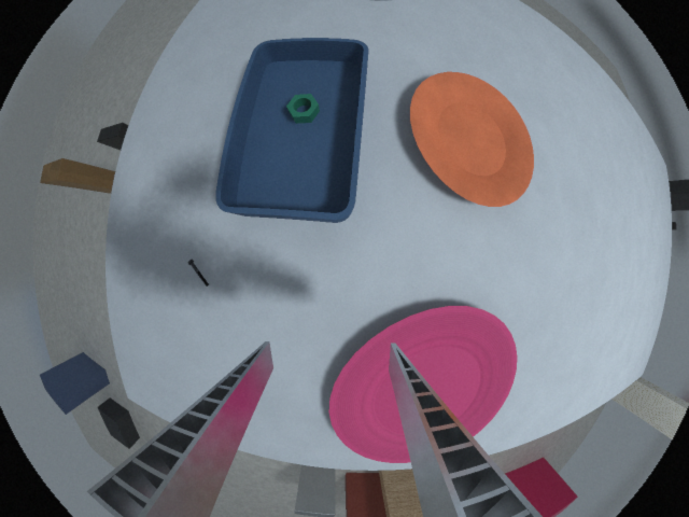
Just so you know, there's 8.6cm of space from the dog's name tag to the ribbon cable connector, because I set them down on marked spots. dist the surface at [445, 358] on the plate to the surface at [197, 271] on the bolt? 26.7cm
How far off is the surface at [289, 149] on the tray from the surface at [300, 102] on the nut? 4.9cm
